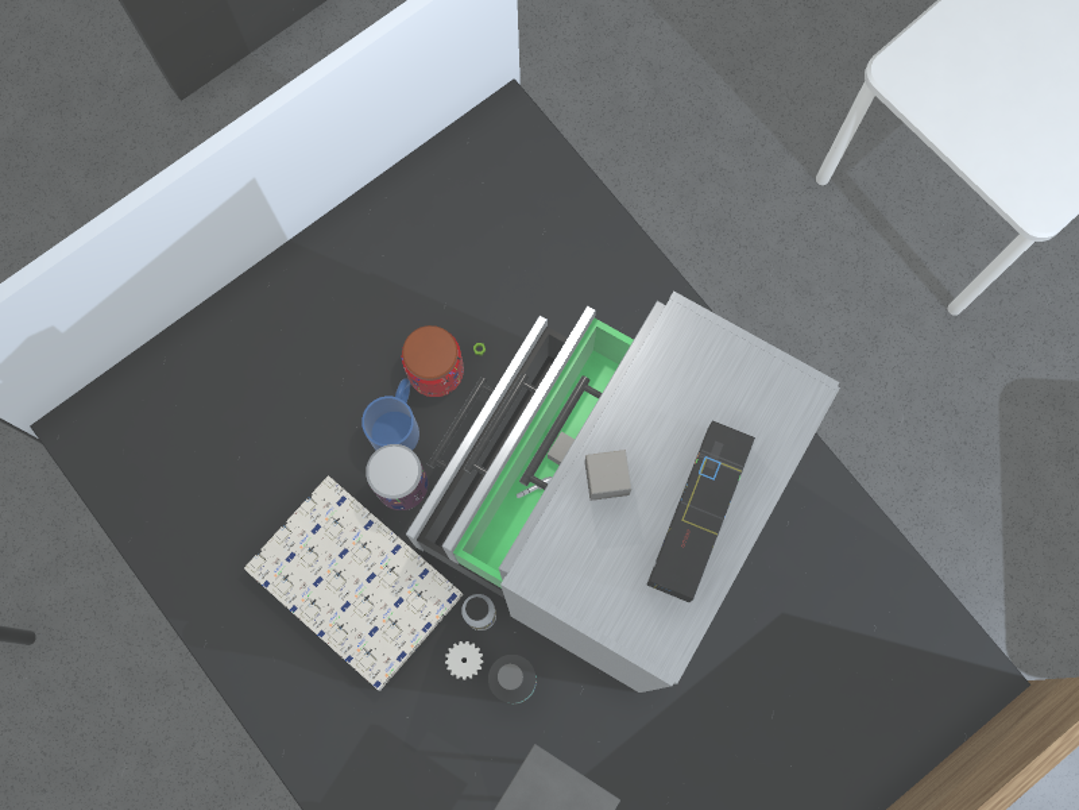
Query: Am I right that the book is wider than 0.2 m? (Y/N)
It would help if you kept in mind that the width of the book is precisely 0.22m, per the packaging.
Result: Y.
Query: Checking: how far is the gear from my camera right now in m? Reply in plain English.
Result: 2.28 m.
